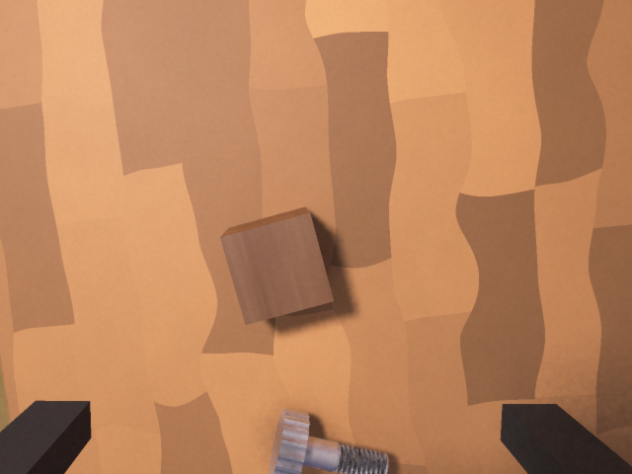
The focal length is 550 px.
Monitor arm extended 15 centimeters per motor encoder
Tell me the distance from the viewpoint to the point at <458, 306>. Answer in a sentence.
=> It's 31.2 centimeters away.
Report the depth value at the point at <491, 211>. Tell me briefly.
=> Depth: 30.6 centimeters.
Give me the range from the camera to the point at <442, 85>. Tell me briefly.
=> Looks like 29.6 centimeters.
